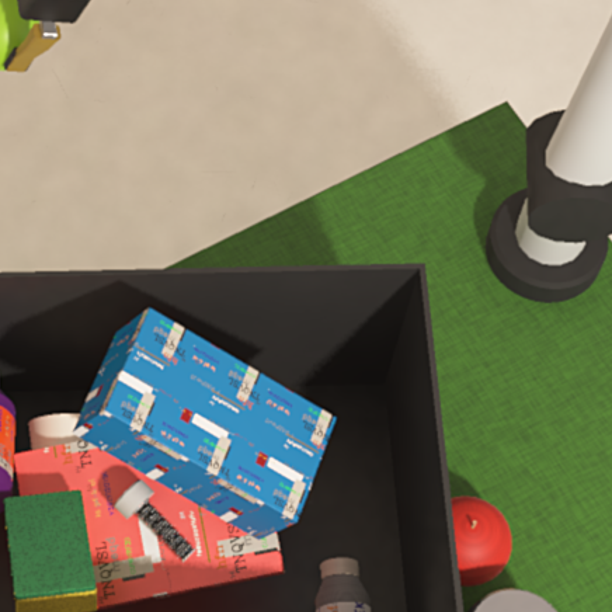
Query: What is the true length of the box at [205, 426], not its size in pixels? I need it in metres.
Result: about 0.18 m
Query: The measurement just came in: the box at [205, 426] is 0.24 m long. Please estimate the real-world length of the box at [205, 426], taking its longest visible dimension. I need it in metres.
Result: 0.24 m
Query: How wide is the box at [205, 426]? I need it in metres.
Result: about 0.15 m
